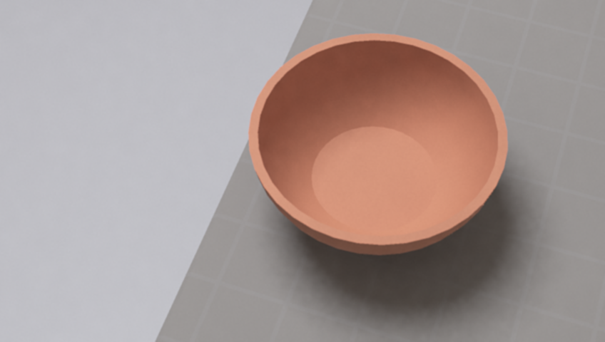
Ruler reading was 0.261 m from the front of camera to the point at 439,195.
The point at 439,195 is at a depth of 0.261 m.
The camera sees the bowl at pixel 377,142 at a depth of 0.271 m.
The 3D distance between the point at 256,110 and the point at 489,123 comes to 0.057 m.
